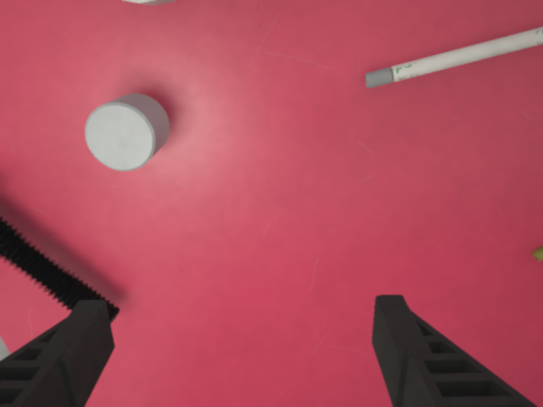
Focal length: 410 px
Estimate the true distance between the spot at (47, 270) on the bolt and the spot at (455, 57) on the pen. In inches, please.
10.1
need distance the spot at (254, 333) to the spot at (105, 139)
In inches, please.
6.6
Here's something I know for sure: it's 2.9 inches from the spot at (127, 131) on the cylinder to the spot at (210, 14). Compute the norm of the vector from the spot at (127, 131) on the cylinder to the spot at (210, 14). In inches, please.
2.9
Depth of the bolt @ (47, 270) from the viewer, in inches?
9.5
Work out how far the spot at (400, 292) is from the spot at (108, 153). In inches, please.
7.9
